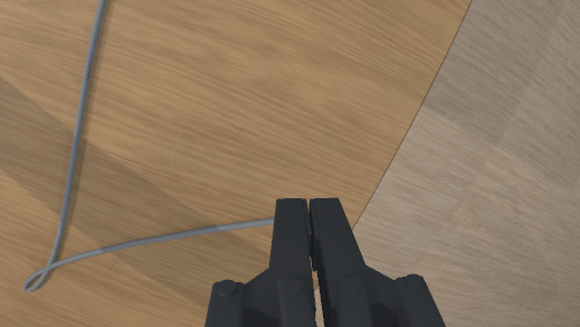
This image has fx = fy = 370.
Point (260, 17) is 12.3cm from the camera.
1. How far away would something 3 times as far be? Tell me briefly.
Going by the figure you gave, it's 36.9cm.
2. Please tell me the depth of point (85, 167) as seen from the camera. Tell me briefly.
Depth: 14.1cm.
